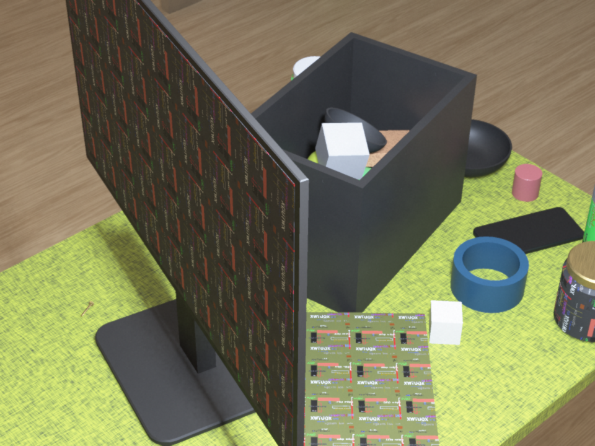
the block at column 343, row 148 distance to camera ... 147 centimetres.
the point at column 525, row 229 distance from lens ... 166 centimetres.
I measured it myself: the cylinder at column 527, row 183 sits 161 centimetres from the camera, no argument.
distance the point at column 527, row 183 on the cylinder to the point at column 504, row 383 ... 35 centimetres.
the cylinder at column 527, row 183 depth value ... 161 centimetres.
